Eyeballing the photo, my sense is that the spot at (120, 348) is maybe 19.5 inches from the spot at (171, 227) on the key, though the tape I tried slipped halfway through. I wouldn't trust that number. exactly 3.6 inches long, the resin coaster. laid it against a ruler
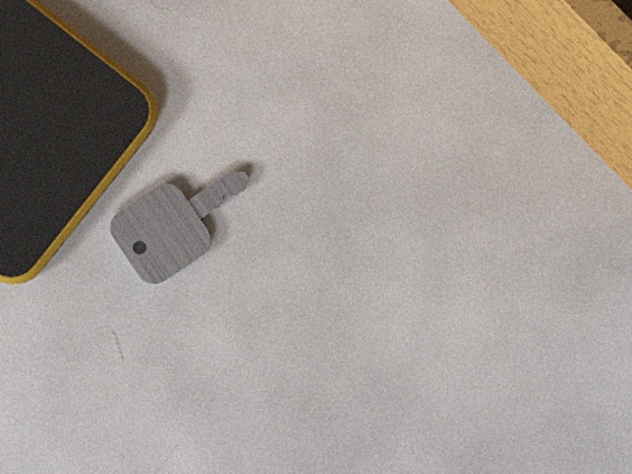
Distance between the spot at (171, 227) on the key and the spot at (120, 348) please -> Around 1.5 inches.
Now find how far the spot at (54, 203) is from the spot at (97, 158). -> Around 0.7 inches.
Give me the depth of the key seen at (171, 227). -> Around 32.1 inches.
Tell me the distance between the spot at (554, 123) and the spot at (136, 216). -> Around 4.9 inches.
